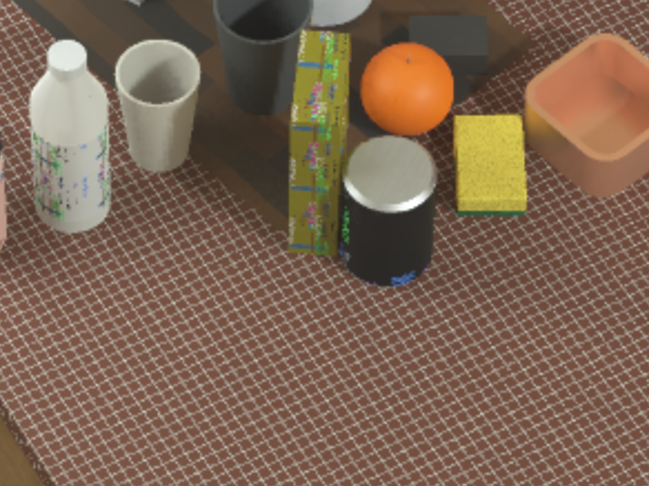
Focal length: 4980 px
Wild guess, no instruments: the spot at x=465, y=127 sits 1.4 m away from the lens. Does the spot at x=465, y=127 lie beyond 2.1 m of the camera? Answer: yes
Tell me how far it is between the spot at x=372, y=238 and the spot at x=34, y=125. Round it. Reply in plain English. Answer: Estimated: 0.3 m.
